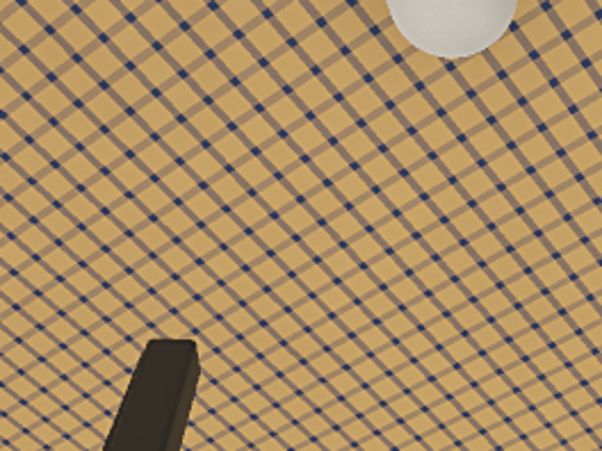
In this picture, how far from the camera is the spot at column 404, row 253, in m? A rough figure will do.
0.31
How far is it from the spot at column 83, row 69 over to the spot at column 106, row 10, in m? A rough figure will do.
0.02
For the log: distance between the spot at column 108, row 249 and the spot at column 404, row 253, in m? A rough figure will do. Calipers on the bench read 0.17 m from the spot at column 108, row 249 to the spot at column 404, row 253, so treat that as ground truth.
0.17
